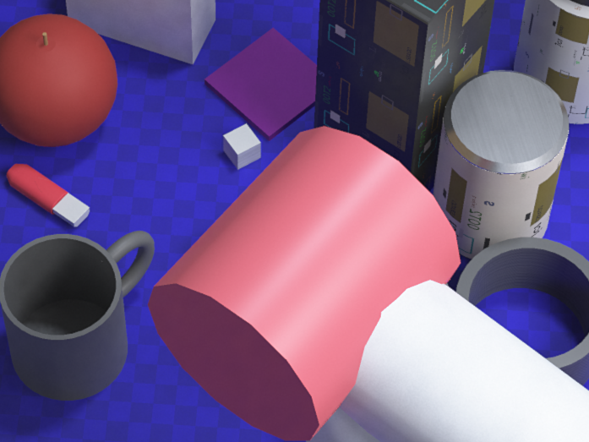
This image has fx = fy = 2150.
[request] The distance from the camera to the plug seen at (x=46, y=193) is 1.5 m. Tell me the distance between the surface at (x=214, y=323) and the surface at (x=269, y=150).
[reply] 0.47 m
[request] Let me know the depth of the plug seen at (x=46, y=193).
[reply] 1.5 m
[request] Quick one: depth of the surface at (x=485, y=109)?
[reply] 1.412 m
